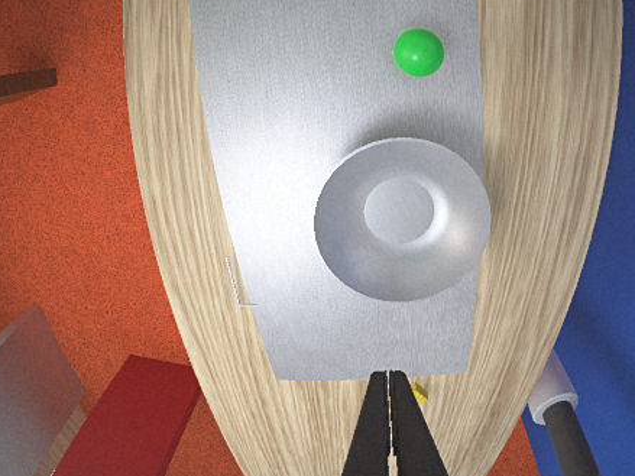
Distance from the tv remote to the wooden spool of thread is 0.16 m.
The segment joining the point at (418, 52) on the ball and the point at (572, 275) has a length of 0.338 m.
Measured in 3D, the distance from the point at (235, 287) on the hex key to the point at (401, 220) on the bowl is 0.224 m.
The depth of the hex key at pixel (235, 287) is 0.442 m.
